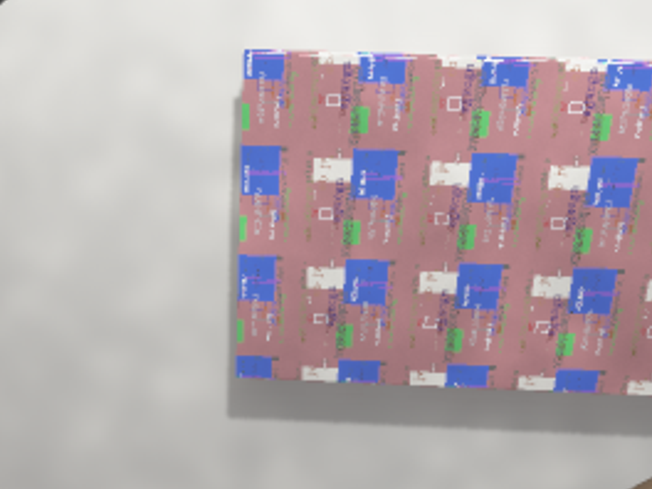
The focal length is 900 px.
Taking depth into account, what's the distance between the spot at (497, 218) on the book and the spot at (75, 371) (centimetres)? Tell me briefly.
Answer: 23 cm
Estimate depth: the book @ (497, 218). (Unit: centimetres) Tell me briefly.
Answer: Maybe 43.4 cm.
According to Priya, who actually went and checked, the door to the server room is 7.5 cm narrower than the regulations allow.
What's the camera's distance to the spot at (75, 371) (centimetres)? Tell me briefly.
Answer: Estimated at 46.8 cm.
